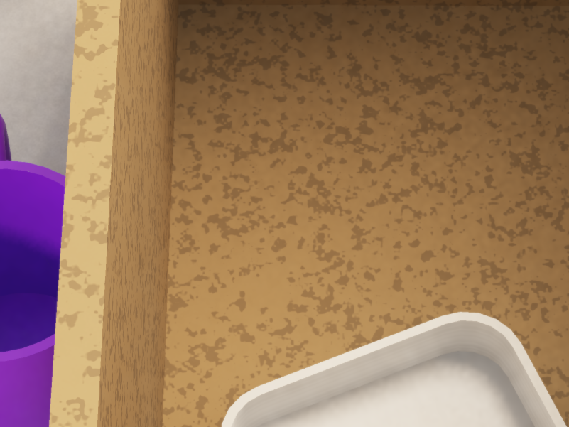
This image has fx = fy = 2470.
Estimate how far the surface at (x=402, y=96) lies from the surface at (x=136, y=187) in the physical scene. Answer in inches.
8.2 inches
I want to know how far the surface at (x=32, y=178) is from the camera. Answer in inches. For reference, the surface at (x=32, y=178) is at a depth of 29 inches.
29 inches
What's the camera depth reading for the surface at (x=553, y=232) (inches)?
31.9 inches
